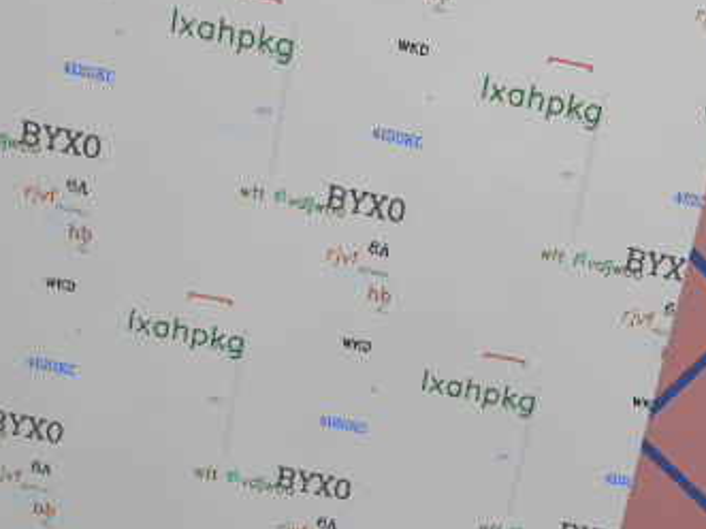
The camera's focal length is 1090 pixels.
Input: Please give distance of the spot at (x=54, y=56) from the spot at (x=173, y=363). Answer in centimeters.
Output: 7.5 centimeters.
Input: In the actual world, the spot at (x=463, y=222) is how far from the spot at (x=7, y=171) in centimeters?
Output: 10.5 centimeters.
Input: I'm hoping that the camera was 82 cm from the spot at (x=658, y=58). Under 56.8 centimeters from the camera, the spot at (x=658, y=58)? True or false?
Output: True.
